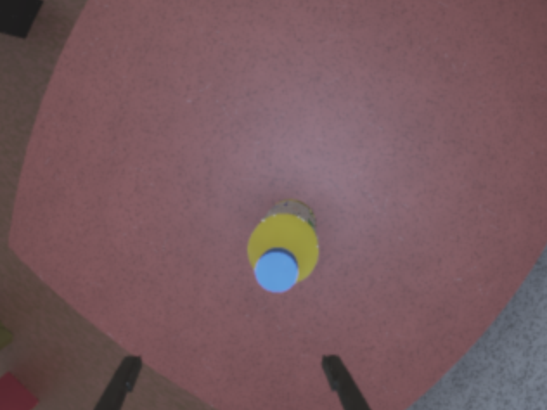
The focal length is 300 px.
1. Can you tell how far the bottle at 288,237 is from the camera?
Around 233 mm.
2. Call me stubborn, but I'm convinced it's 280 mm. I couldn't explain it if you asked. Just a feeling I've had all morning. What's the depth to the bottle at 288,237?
The camera is 233 mm from the bottle at 288,237.
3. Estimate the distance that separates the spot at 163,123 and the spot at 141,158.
57 mm or so.
